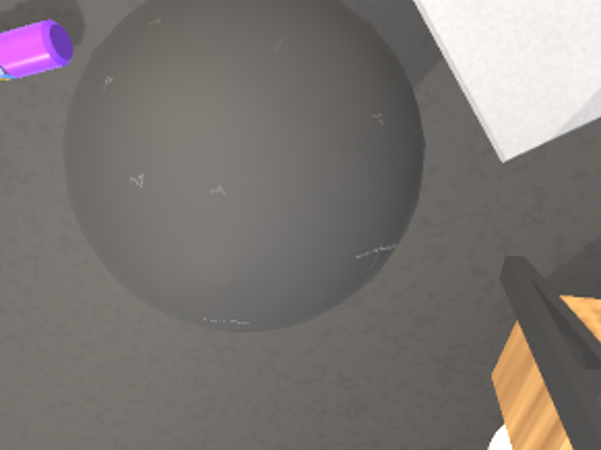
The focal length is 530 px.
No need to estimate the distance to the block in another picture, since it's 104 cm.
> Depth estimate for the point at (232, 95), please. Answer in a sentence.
It's roughly 5.9 cm from the lens.
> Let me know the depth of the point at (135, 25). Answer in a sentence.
It's 6.7 cm away.
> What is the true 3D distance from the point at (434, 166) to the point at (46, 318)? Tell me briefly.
Estimated: 12.1 cm.
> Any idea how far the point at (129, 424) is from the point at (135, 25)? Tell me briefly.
Looks like 16.4 cm.
